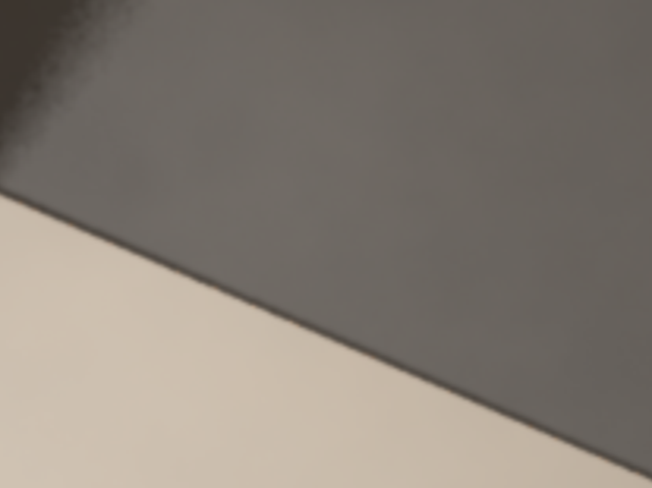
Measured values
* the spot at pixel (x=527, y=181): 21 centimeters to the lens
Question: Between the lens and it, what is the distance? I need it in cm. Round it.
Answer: 21 centimeters

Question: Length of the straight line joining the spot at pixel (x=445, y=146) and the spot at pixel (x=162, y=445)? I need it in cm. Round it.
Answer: 9 centimeters

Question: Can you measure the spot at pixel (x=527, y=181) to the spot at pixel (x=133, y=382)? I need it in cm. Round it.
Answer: 9 centimeters

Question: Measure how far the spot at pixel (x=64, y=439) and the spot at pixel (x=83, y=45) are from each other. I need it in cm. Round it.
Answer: 9 centimeters

